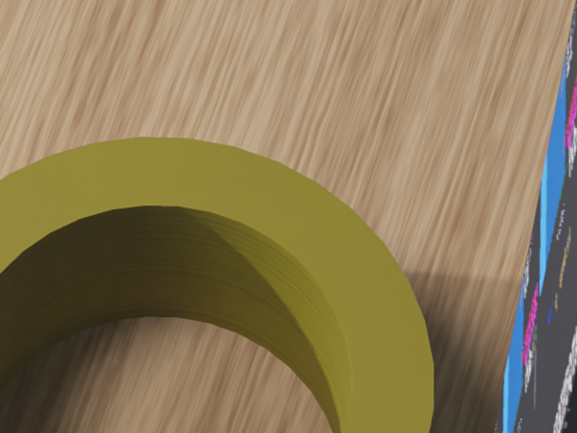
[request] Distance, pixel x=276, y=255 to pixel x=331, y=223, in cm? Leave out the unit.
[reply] 1.3
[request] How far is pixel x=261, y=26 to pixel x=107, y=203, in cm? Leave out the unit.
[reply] 9.2
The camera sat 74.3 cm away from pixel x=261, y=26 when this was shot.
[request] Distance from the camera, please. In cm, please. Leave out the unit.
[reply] 74.3
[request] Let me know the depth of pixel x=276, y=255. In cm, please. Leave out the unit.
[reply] 66.9
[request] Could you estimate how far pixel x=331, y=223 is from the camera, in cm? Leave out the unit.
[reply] 66.7
